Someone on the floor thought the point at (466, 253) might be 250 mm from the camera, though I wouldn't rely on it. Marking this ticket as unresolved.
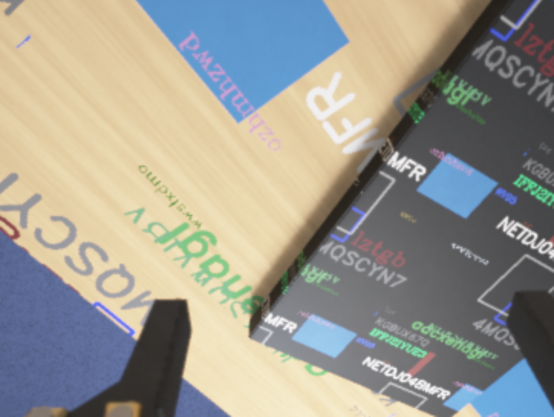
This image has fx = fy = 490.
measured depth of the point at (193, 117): 227 mm
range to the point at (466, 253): 247 mm
